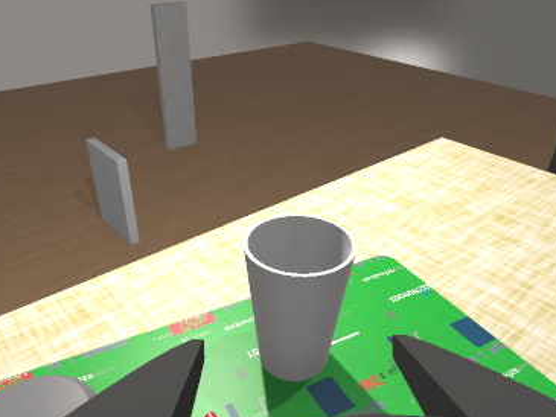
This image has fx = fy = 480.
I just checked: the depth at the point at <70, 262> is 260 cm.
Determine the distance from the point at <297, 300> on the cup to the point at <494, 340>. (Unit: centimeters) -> 26.6
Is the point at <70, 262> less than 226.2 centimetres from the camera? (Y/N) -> N
